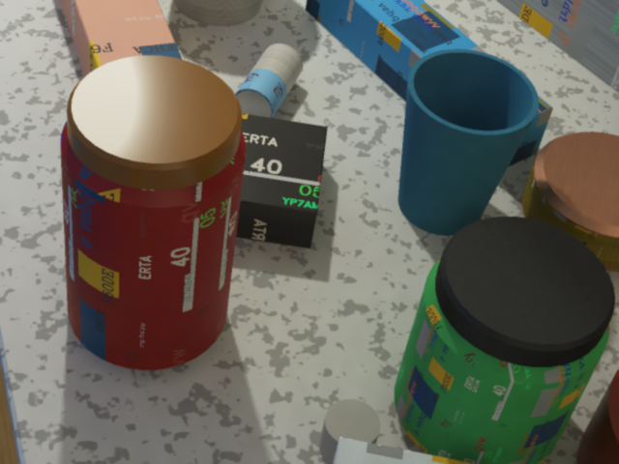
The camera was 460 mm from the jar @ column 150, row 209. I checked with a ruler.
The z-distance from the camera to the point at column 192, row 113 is 472 mm.
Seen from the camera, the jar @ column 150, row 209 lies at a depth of 460 mm.
